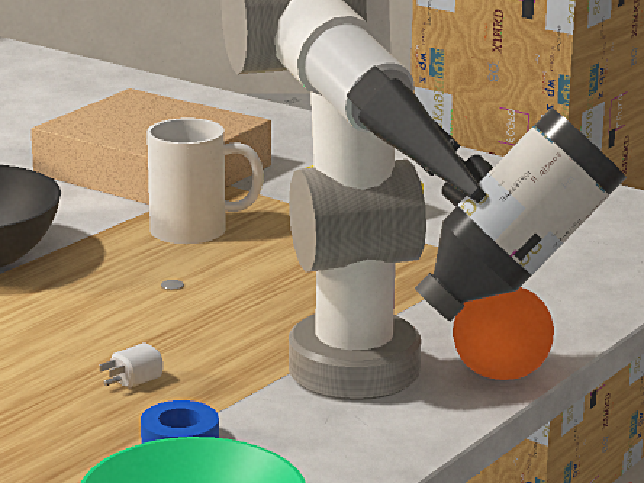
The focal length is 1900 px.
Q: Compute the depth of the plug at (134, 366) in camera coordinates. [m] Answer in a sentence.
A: It's roughly 1.5m from the lens.
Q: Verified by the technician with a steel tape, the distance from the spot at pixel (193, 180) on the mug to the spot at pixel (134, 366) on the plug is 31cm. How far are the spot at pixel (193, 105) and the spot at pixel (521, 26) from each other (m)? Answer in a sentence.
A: I get 0.93m.
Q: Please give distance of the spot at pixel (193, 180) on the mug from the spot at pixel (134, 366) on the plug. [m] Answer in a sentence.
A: No need to estimate: it's 0.31m.
